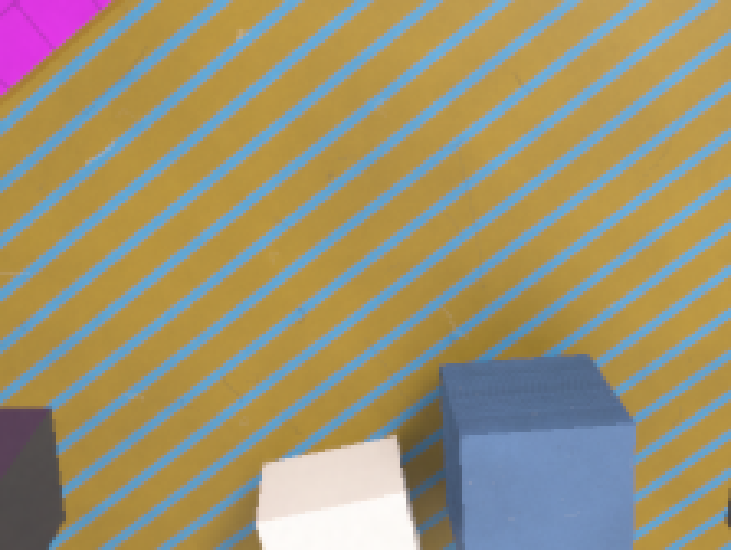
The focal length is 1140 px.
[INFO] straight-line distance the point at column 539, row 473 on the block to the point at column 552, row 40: 0.11 metres
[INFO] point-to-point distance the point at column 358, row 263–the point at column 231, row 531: 0.09 metres
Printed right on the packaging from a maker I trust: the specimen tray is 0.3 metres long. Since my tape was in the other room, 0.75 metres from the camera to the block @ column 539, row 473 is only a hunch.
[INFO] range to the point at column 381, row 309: 0.31 metres
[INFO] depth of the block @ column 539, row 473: 0.26 metres
